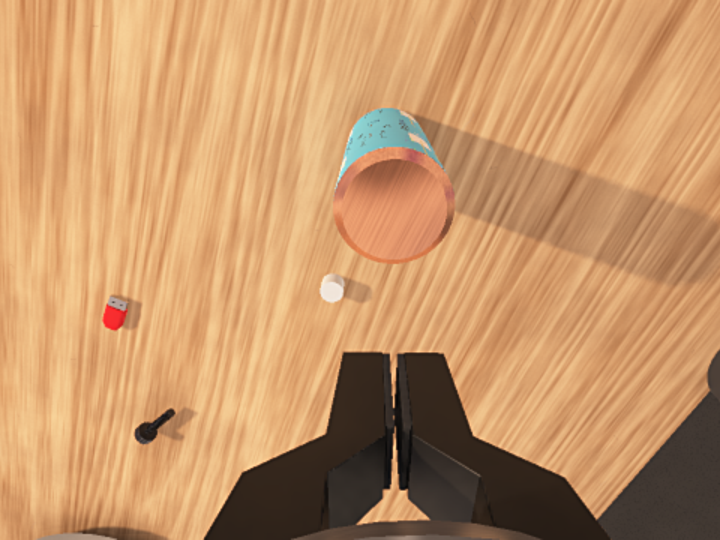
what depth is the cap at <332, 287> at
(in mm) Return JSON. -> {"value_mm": 349}
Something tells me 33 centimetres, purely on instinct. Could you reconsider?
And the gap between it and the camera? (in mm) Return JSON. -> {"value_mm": 349}
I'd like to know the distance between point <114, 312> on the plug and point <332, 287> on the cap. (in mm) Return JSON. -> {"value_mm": 179}
